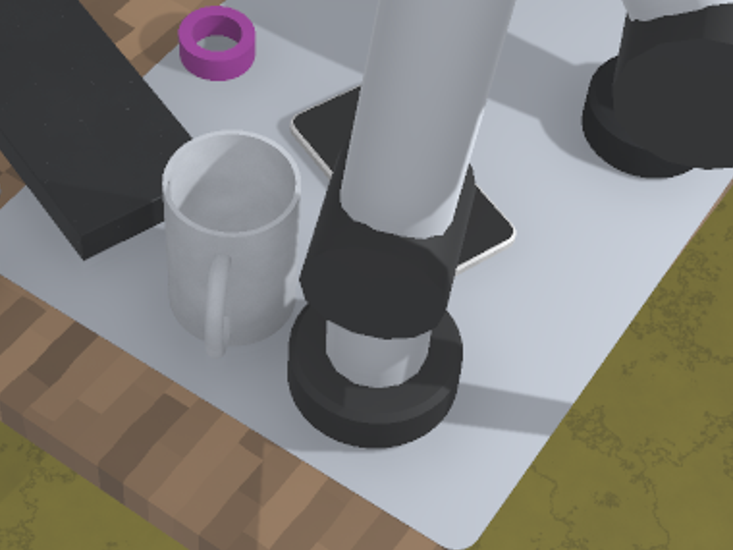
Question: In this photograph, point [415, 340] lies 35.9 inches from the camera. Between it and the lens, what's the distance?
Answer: 35.9 inches.

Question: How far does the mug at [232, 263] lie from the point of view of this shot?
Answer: That's 36.4 inches.

